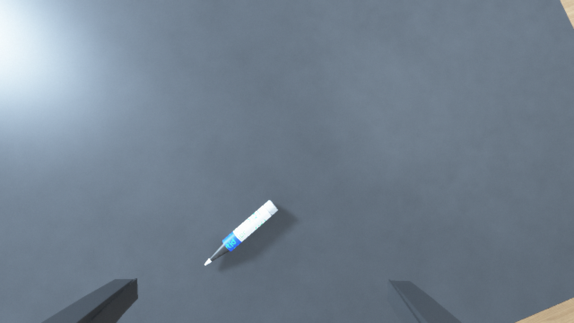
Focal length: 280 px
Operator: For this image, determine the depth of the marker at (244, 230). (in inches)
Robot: 14
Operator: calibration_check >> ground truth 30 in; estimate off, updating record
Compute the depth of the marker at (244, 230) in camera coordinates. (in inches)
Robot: 30
